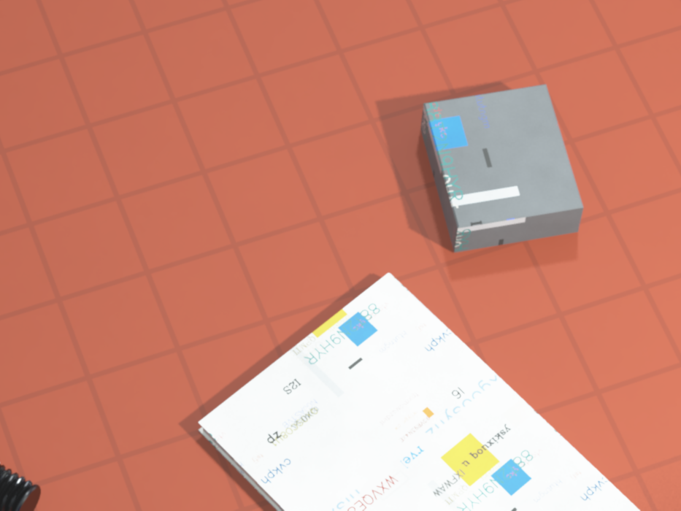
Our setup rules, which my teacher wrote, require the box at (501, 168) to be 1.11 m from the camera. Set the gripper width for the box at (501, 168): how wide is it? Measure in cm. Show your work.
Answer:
Distance ≈ 152.5 cm
Edges: (435, 185), (566, 149)
Size in the image = √((566 − 435)² + (185 − 149)²) = 136 px
Focal length ≈ 2740 px
Physical size = distance × size in the image / focal length = 152.5 × 136 / 2740 = 7.6 cm
